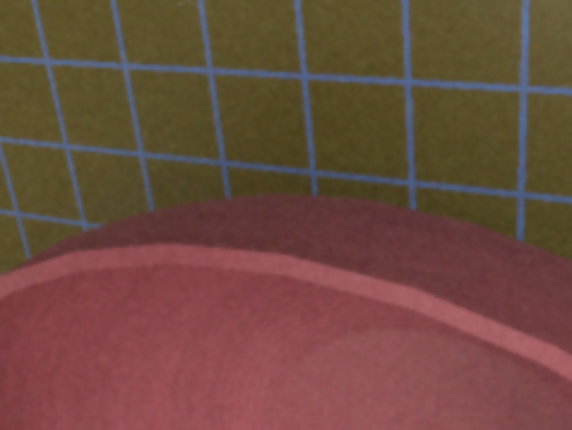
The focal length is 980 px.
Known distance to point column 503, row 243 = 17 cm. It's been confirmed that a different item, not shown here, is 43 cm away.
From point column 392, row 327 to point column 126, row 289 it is 7 cm.
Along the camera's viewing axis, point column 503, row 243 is 17 cm out.
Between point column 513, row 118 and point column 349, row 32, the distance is 4 cm.
